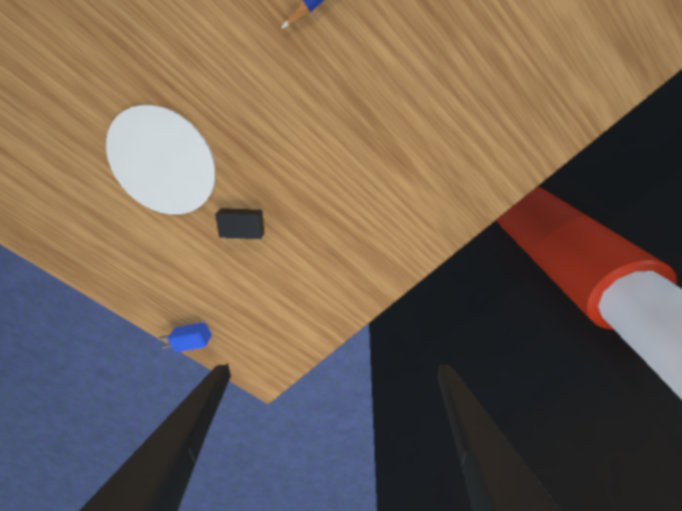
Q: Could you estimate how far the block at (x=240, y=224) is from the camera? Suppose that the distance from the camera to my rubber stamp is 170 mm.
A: ~353 mm.
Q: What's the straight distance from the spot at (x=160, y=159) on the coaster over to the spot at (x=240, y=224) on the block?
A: ~93 mm.
